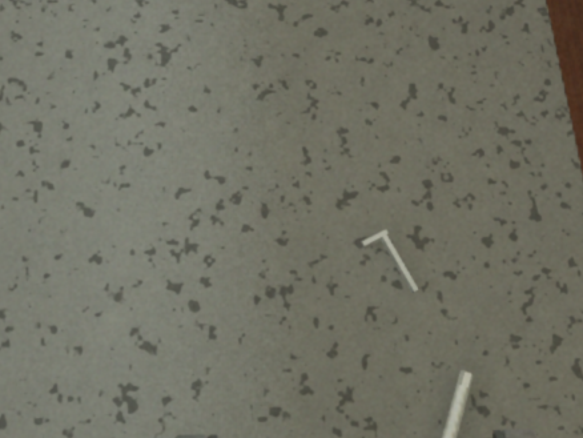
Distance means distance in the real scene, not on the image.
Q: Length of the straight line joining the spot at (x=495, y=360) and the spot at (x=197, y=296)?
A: 8.3 inches.
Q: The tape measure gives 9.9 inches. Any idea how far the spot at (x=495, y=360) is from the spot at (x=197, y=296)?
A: 9.9 inches.
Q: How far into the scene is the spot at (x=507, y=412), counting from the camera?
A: 18.8 inches.
